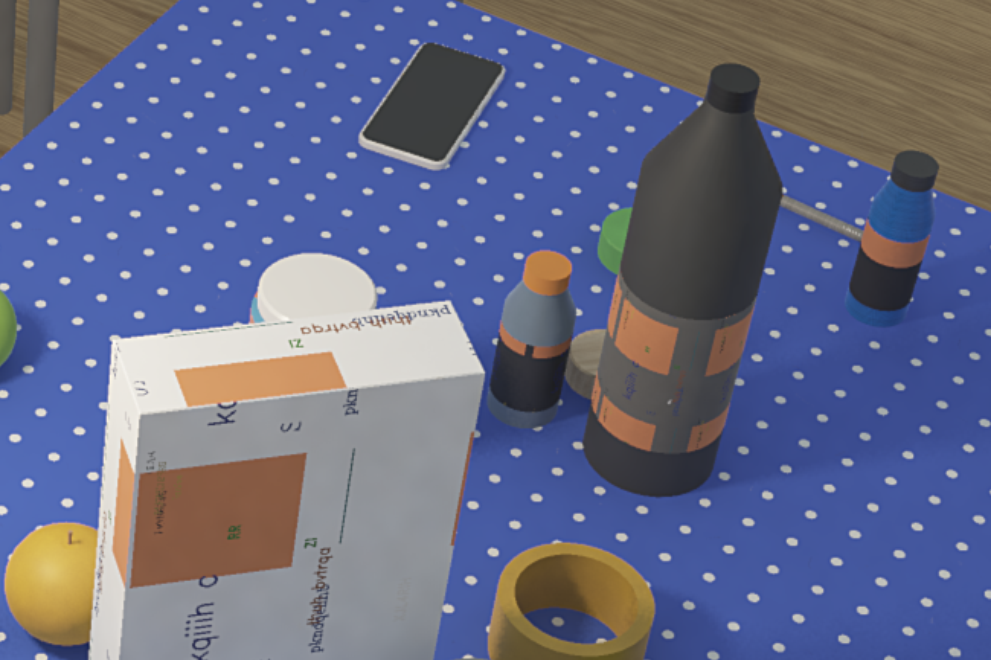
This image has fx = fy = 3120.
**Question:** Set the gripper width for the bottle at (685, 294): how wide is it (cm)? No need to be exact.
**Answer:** roughly 9 cm

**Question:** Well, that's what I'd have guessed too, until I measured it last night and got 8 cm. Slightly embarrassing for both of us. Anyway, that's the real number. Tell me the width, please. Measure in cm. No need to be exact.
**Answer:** 8 cm

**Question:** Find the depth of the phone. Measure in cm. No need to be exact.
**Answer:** roughly 220 cm

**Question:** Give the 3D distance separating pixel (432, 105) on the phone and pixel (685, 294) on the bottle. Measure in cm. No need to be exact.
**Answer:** roughly 42 cm

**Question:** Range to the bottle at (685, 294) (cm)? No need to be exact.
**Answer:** roughly 181 cm

